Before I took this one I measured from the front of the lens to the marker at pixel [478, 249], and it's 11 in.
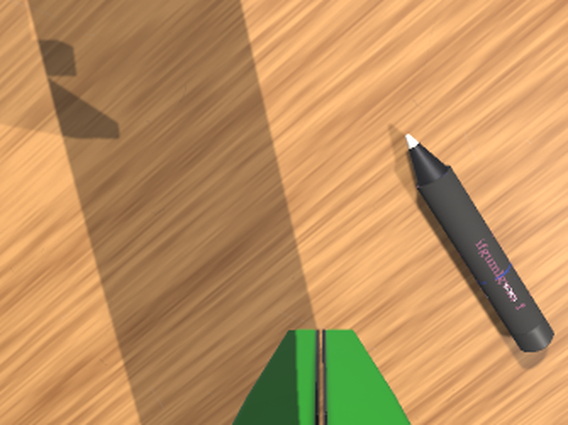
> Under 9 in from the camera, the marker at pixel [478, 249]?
no
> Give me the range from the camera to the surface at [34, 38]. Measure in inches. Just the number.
11
